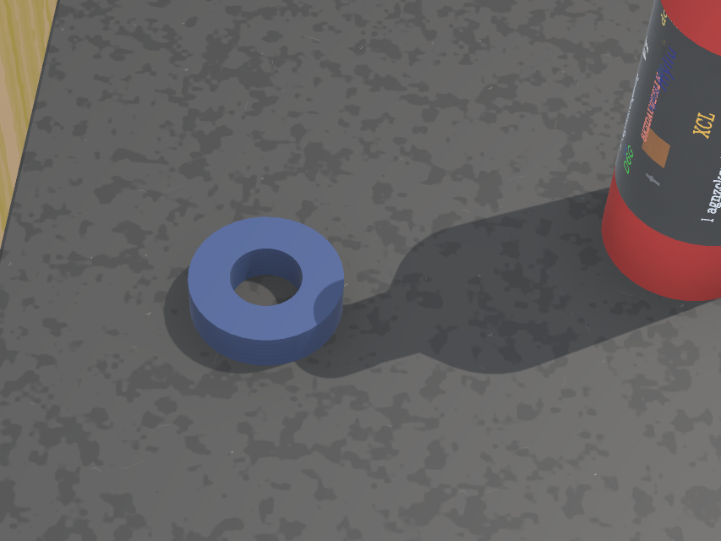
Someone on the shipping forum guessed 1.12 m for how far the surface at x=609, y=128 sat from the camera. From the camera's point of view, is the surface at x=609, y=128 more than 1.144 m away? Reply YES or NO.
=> NO
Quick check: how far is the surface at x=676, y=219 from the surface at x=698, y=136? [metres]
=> ~0.052 m
